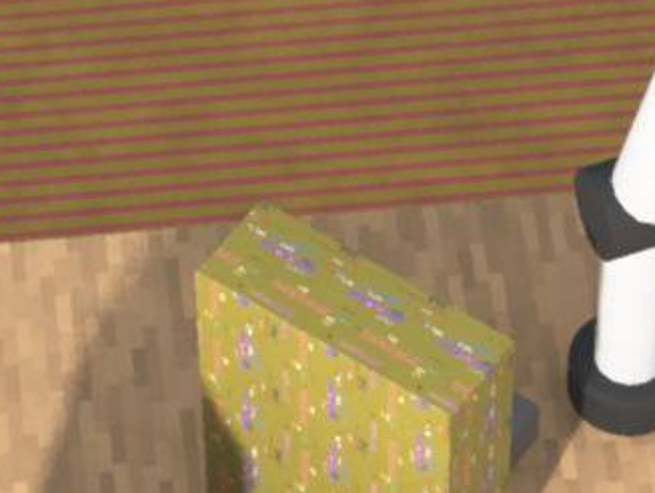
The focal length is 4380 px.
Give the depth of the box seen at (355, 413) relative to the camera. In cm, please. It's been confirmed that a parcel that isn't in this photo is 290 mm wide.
233 centimeters
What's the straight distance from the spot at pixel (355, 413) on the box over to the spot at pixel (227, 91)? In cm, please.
147 centimeters
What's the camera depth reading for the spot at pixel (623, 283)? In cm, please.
243 centimeters
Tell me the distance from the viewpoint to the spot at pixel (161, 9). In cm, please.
384 centimeters
